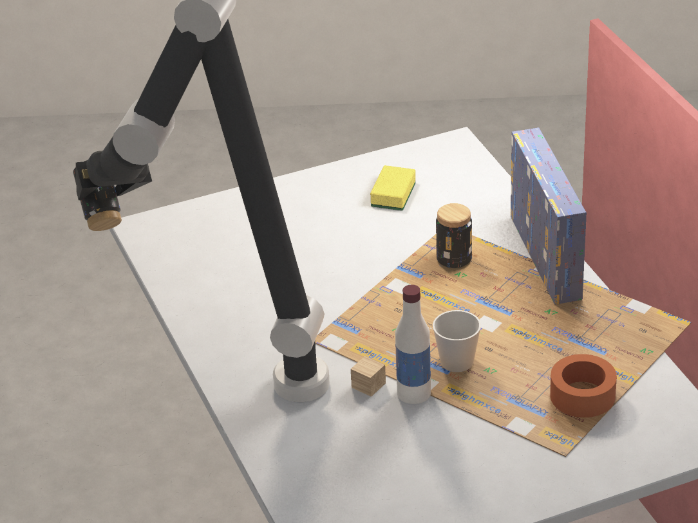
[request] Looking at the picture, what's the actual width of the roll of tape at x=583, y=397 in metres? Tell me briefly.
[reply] The span of the roll of tape at x=583, y=397 from edge to edge is 0.11 meters.
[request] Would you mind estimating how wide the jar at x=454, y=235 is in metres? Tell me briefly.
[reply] The width of the jar at x=454, y=235 is 0.07 meters.
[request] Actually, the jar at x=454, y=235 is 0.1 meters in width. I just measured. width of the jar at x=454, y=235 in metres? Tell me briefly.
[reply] Width-wise, the jar at x=454, y=235 comes in at 0.1 meters.
